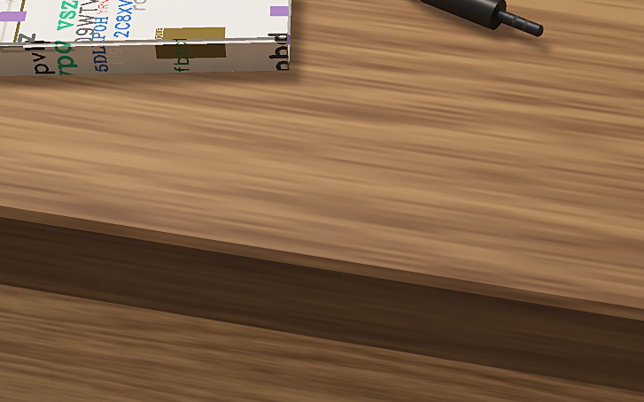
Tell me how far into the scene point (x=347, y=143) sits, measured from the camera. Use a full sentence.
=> In camera coordinates, point (x=347, y=143) has a depth of 463 mm.
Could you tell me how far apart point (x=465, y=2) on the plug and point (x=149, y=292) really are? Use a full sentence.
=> Measured point to point, point (x=465, y=2) on the plug and point (x=149, y=292) are 121 mm apart.
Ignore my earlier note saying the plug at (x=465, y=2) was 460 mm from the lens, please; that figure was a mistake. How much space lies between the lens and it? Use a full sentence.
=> Along the camera's viewing axis, the plug at (x=465, y=2) is 492 mm out.
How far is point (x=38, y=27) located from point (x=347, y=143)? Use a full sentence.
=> Point (x=38, y=27) and point (x=347, y=143) are 93 mm apart.
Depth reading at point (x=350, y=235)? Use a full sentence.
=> The camera is separated from point (x=350, y=235) by 438 mm.
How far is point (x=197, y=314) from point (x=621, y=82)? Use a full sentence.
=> The Euclidean distance from point (x=197, y=314) to point (x=621, y=82) measures 131 mm.
